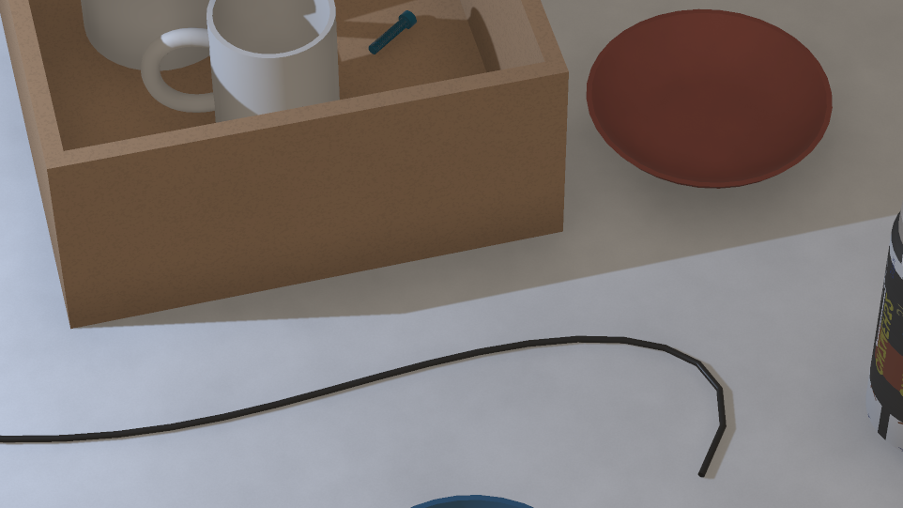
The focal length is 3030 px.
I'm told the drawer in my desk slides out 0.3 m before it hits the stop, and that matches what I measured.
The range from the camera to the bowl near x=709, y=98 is 1.7 m.
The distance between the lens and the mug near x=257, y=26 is 1.6 m.
